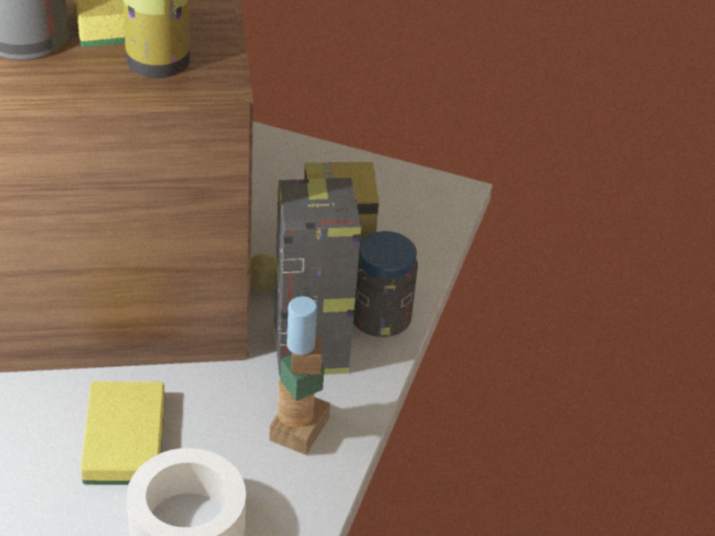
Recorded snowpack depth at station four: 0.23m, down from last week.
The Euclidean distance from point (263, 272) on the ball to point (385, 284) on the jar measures 0.15m.
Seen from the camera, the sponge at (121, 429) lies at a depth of 1.47m.
